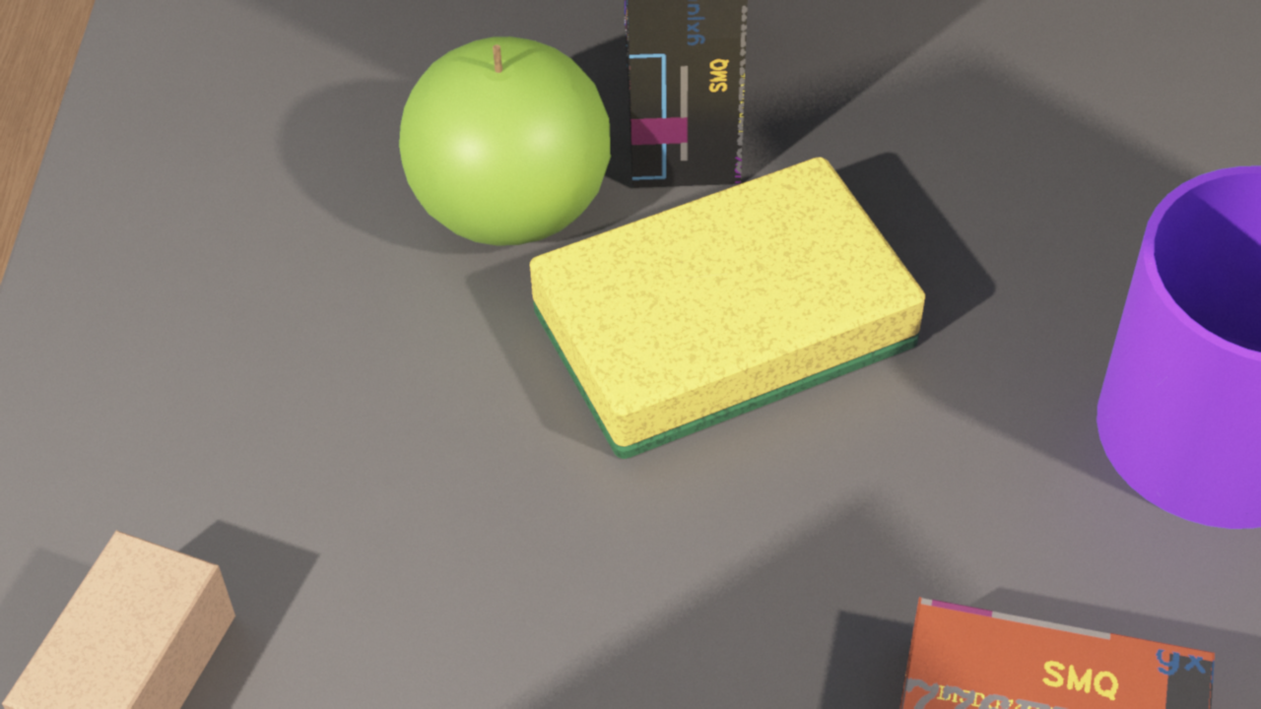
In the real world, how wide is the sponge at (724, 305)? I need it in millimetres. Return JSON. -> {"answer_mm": 74}
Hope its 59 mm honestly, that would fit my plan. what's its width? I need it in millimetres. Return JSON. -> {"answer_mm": 74}
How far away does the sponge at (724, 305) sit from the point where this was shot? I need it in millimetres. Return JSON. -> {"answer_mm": 642}
